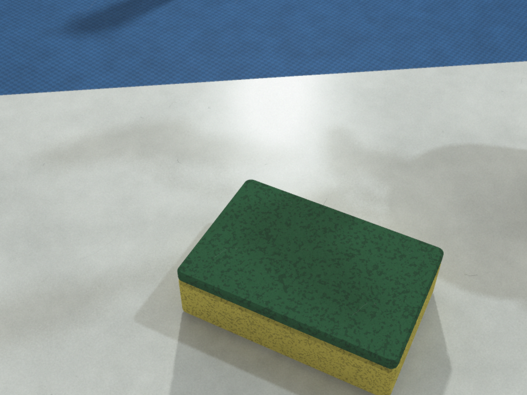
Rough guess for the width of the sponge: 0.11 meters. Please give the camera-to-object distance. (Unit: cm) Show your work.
True size ≈ 7.4 cm
Edges: (276, 351), (334, 209)
Apparent size = √((334 - 276)² + (351 - 209)²) = 153 px
Focal length ≈ 690 px
Depth = focal length × true size / apparent size = 690 × 7.4 / 153 = 33.4 cm
